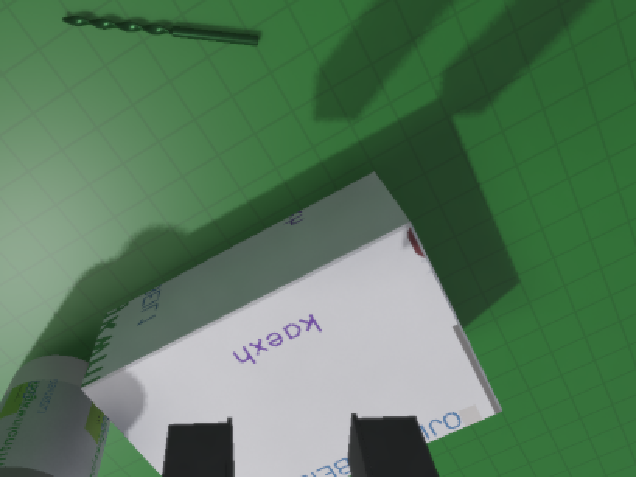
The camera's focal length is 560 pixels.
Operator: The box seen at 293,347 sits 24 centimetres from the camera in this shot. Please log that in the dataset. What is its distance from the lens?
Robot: 24 centimetres
